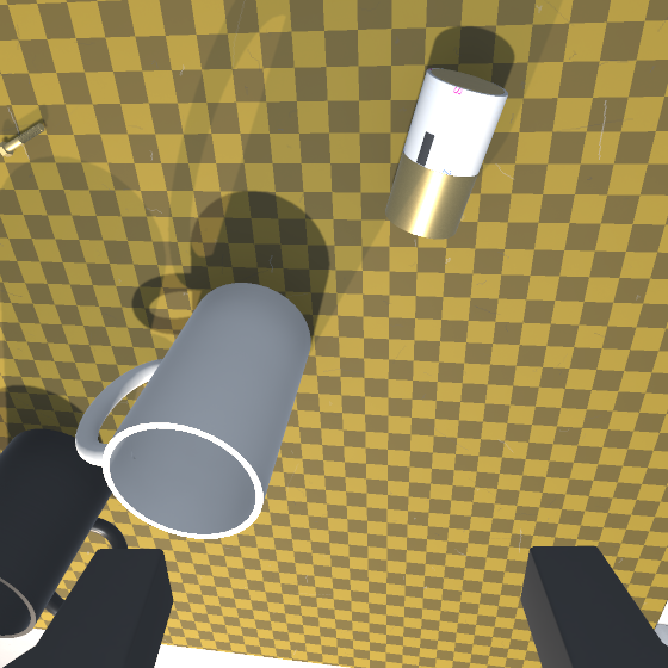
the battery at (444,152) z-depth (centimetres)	23
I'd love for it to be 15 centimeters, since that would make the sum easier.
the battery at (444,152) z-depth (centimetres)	23
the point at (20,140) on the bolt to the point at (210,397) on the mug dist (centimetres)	16
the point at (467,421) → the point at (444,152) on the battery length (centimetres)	17
